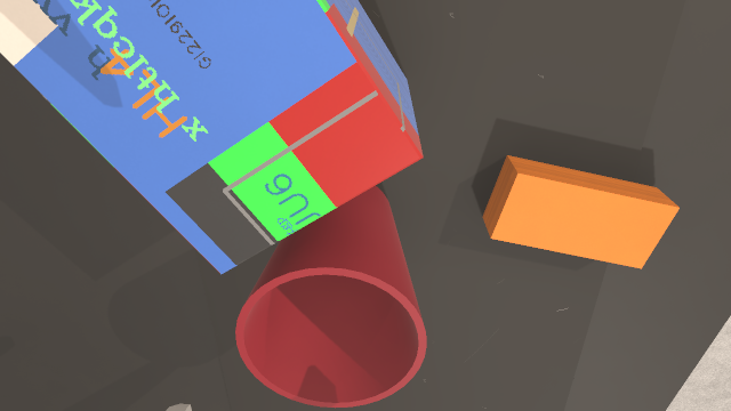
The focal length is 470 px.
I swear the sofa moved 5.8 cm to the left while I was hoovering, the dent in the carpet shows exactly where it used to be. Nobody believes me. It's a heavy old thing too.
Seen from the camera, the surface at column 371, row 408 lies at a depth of 33 cm.
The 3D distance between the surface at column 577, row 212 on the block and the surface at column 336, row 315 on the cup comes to 13 cm.
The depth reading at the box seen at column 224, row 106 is 13 cm.
